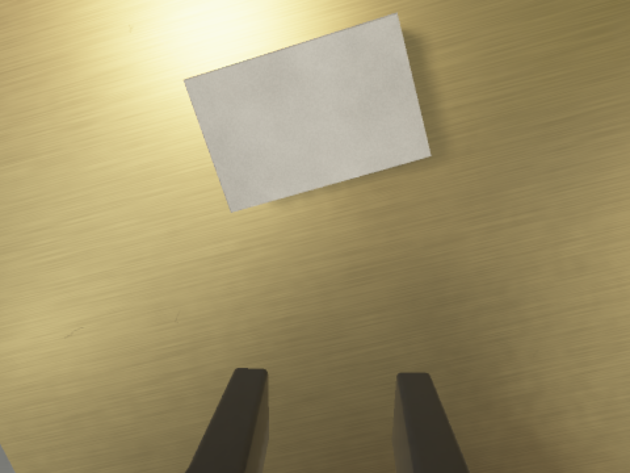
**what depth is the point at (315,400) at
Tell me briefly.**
It's 302 mm away.

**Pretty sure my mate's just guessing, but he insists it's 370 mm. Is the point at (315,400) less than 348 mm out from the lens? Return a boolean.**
true

